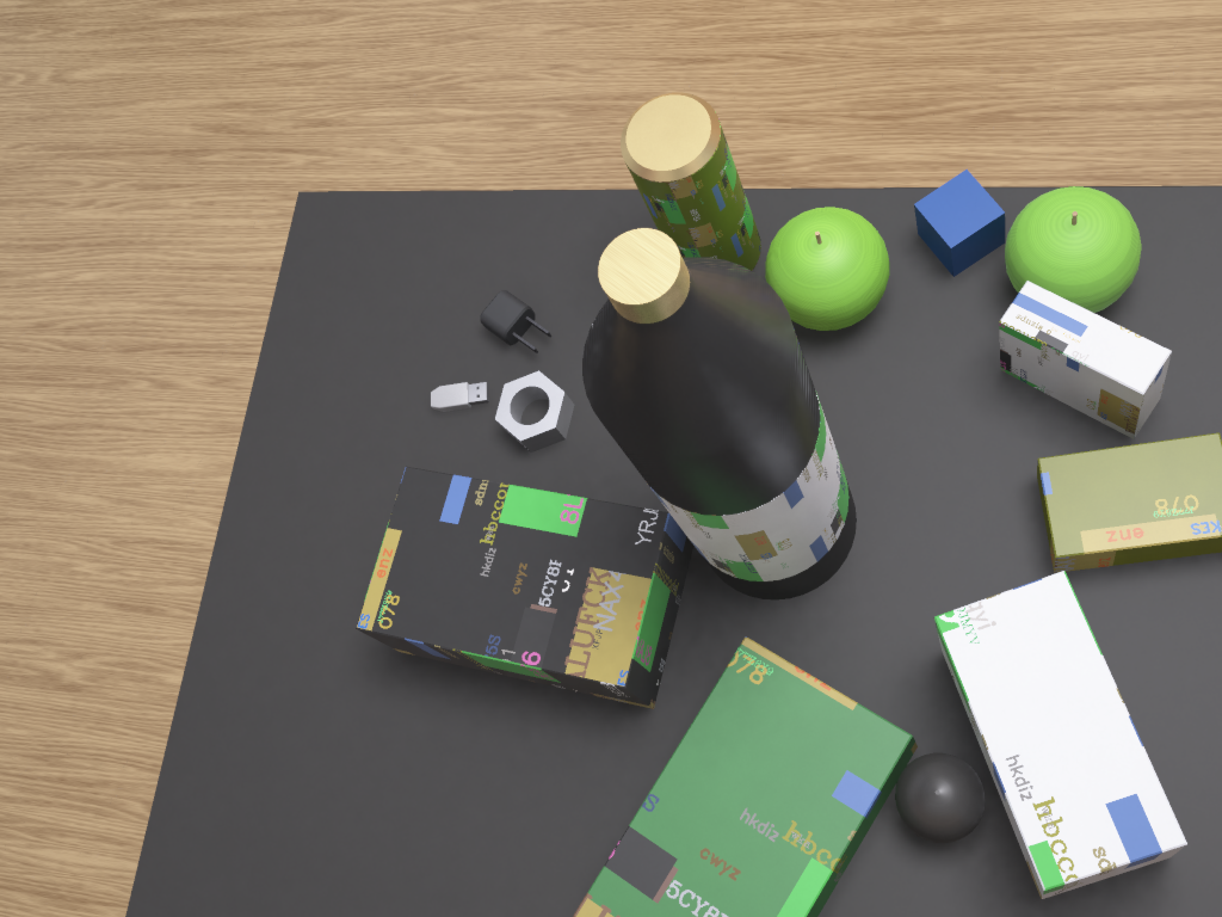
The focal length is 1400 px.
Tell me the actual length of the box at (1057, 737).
It's about 0.131 m long.
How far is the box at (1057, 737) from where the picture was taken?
I'd estimate 0.627 m.
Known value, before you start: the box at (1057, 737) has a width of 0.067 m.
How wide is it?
The answer is 0.067 m.
